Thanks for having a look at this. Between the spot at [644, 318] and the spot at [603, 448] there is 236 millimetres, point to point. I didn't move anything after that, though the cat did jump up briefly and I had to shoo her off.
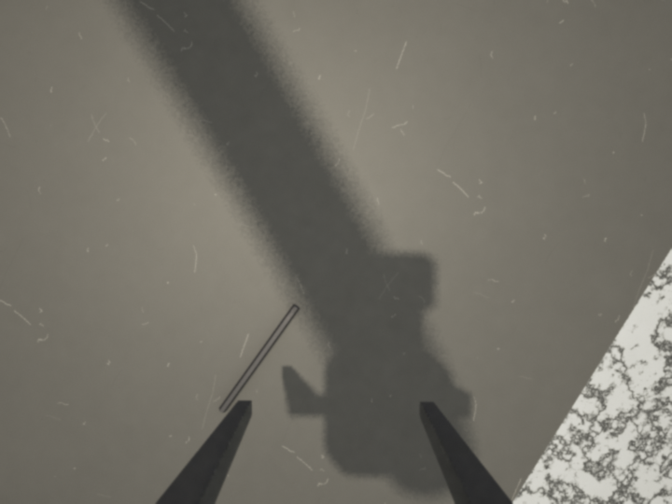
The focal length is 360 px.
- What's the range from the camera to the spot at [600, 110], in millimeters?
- Approx. 125 millimetres
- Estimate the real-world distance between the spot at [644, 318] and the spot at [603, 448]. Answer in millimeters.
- 236 millimetres
